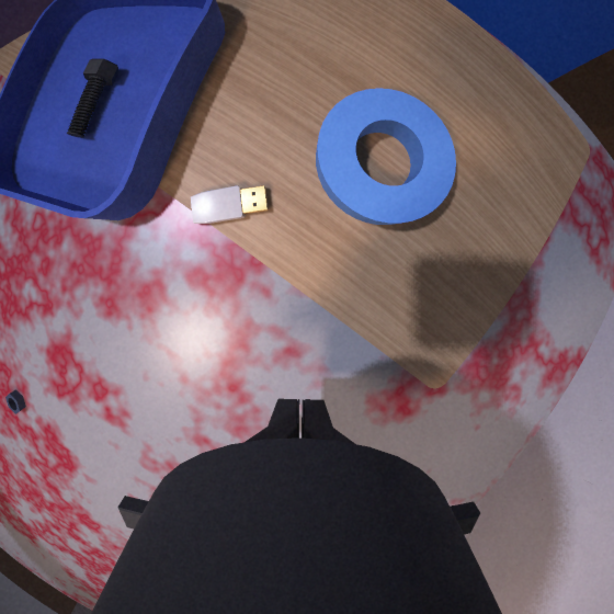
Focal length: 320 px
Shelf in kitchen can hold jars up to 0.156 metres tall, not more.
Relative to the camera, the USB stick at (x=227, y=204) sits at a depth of 0.143 metres.
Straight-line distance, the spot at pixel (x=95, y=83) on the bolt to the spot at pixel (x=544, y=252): 0.28 metres.
